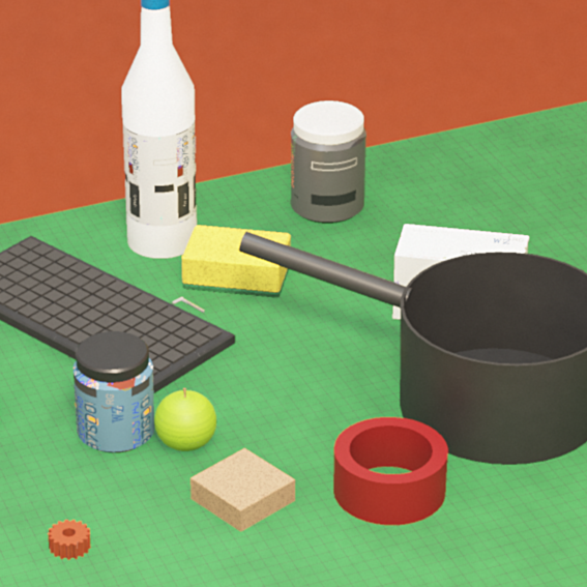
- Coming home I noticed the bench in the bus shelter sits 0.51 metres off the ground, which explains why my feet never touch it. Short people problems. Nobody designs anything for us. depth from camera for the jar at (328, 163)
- ~2.57 metres.
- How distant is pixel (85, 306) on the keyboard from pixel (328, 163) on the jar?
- ~0.32 metres.
